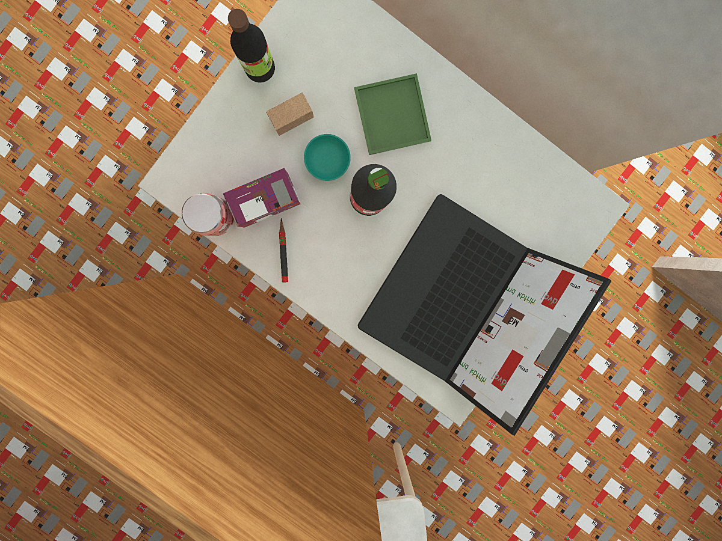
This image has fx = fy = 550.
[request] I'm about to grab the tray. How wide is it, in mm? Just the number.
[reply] 127
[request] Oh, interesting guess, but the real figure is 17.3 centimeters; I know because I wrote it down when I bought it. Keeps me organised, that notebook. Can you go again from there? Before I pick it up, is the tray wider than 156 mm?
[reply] Yes.
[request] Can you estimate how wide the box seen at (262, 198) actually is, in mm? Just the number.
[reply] 99
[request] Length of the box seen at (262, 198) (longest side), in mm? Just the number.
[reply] 170
